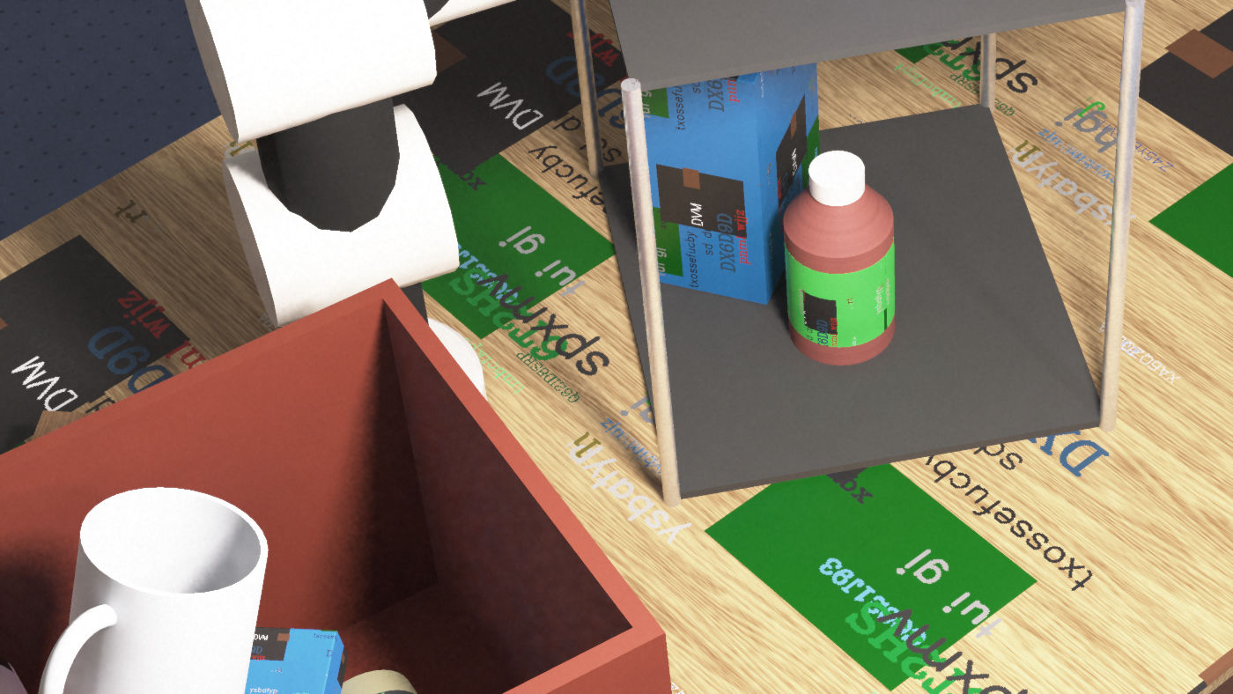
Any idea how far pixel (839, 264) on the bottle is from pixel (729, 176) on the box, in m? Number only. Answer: 0.08
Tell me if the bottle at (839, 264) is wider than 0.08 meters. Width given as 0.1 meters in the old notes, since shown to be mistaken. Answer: no
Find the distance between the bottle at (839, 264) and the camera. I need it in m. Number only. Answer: 1.56
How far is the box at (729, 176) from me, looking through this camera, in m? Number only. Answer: 1.59
